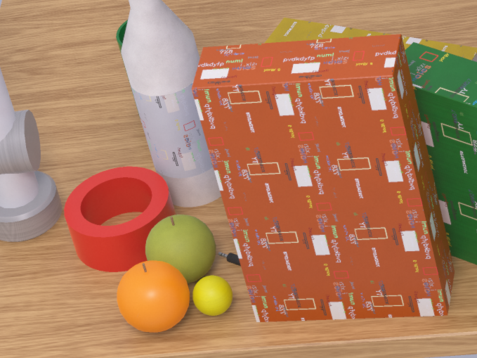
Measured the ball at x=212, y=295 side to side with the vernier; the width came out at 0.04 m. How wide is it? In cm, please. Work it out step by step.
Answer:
True span ≈ 4.0 cm (your figure)
There's nothing to calculate: the width is 4.0 cm.
